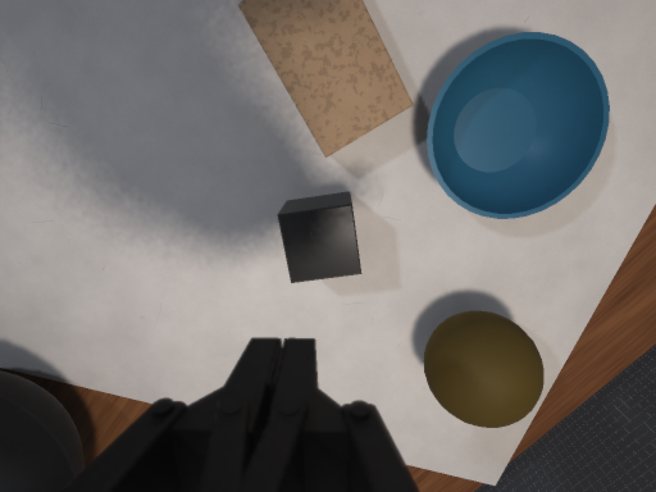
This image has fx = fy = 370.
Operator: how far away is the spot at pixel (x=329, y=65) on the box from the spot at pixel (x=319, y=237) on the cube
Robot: 91 mm
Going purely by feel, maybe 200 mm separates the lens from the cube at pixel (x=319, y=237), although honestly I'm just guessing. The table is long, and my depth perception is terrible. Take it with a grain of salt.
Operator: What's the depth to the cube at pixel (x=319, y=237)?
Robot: 209 mm
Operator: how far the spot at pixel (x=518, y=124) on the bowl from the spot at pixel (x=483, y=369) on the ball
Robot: 146 mm
